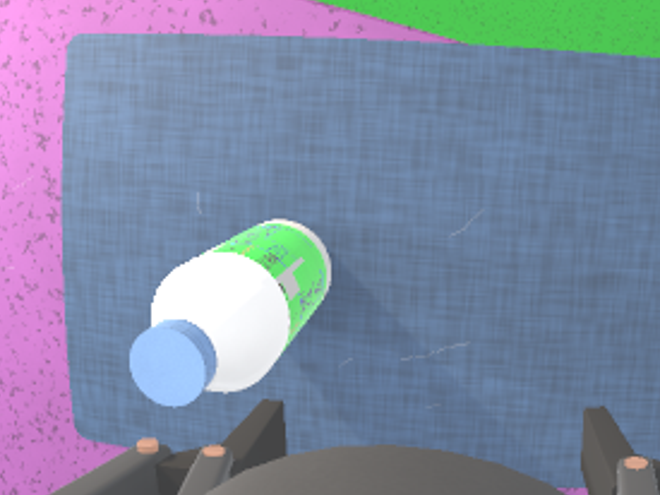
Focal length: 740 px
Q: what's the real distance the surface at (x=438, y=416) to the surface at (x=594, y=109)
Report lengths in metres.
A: 0.203m.
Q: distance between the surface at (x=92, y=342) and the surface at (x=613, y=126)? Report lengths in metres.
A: 0.349m.
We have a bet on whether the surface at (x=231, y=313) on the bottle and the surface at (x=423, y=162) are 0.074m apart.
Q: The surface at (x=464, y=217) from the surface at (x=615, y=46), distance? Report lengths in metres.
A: 0.827m.
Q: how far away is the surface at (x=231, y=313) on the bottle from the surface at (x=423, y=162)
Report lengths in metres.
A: 0.167m.
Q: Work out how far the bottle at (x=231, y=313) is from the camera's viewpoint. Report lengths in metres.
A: 0.288m.
